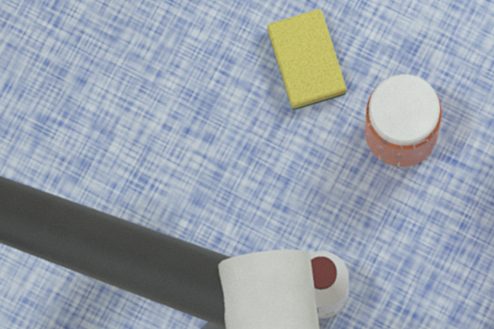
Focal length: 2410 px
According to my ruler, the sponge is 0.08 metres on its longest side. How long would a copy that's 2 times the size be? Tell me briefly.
Going by the figure you gave, it's 0.16 metres.

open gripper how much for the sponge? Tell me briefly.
0.05 metres

